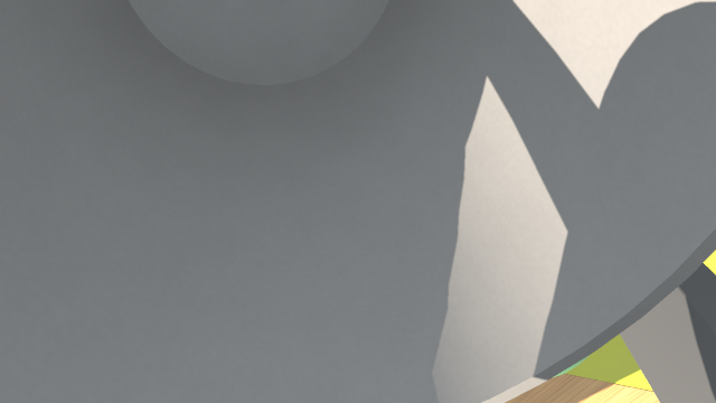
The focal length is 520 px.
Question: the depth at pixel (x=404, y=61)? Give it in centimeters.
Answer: It's roughly 9.7 cm from the lens.

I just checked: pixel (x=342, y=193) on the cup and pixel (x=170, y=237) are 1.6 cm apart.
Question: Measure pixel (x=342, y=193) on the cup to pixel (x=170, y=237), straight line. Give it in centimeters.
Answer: It's 1.6 cm, as stated.

